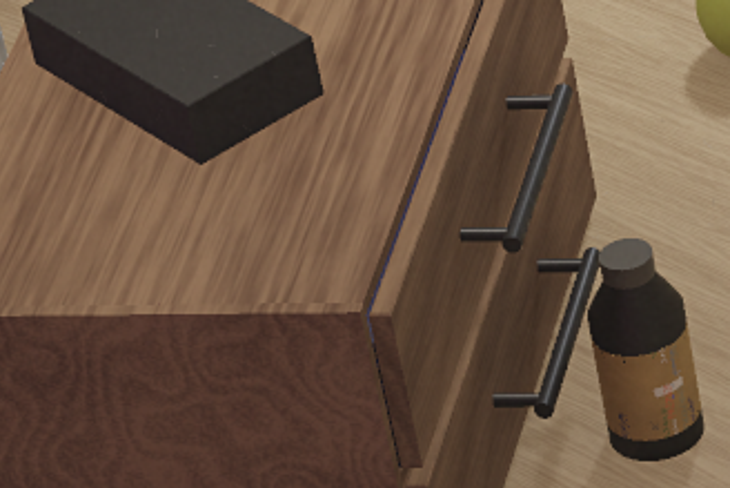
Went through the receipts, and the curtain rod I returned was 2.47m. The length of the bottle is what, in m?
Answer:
around 0.13 m
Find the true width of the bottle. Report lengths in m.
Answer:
It's about 0.05 m across.
